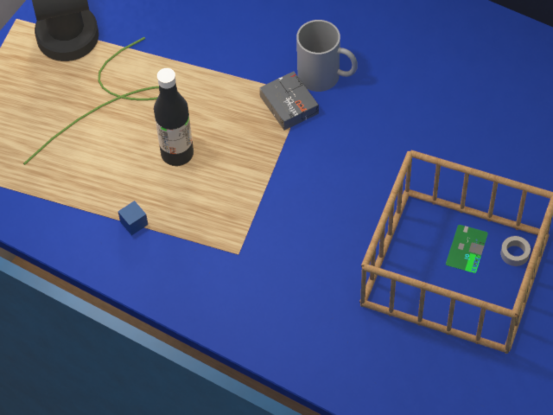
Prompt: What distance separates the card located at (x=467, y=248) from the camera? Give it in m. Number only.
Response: 2.64

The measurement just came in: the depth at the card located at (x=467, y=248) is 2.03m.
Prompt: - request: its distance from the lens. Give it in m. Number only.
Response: 2.03

